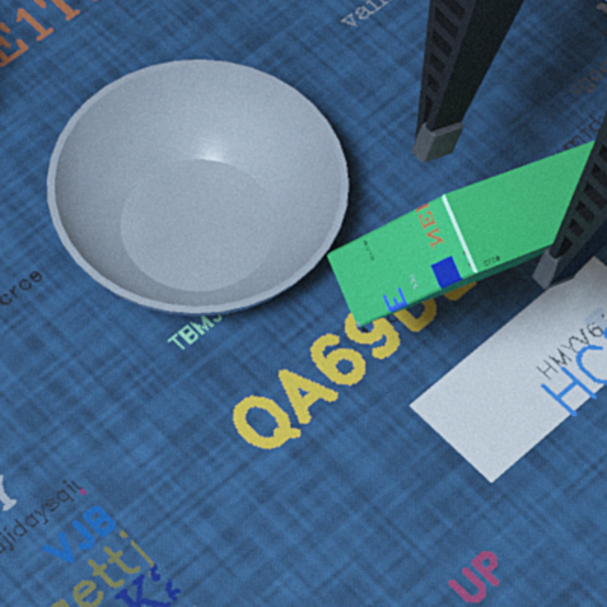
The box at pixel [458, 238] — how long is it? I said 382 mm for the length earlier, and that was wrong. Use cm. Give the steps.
Distance from the camera ≈ 90.4 cm
Endpoints: (340, 285), (573, 193)
Size in the image = √((573 - 340)² + (285 - 193)²) = 251 px
Focal length ≈ 2480 px
Real size = distance from the camera × size in the image / focal length = 90.4 × 251 / 2480 = 9.1 cm
